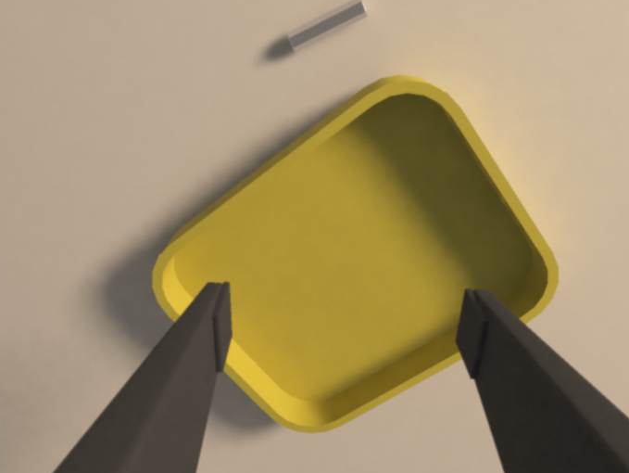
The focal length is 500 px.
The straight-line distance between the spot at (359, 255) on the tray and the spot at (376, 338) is 5 centimetres.
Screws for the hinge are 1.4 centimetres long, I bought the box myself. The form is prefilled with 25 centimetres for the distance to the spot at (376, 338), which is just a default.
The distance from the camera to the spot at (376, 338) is 26.4 centimetres.
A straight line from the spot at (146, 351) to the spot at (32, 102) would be 13.8 centimetres long.
